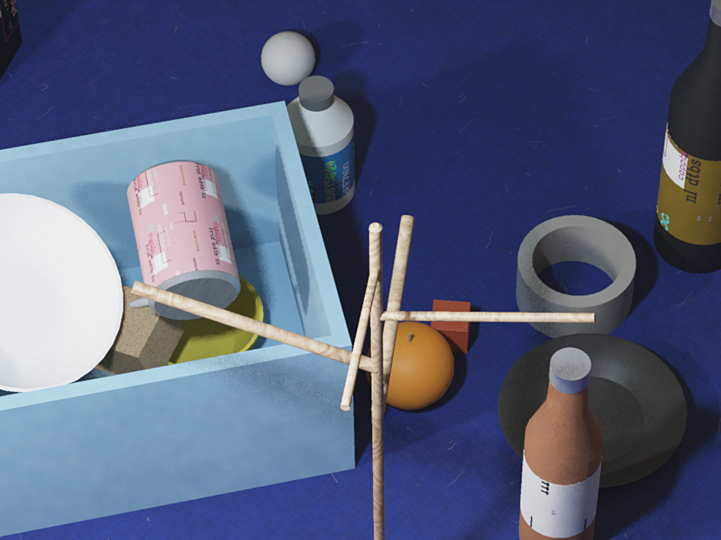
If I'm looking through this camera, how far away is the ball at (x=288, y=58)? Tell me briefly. Estimated at 2.36 m.
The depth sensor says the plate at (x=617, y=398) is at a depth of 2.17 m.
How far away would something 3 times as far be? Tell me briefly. It works out to 6.51 m.
